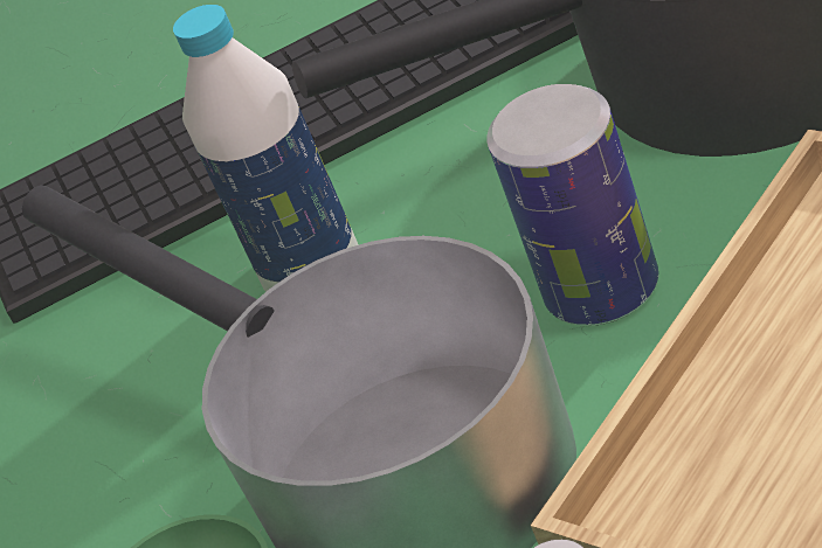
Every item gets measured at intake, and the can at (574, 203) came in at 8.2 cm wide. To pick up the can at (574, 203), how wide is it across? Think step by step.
True size = 8.2 cm (from the question)
There's nothing to calculate: the width is 8.2 cm.
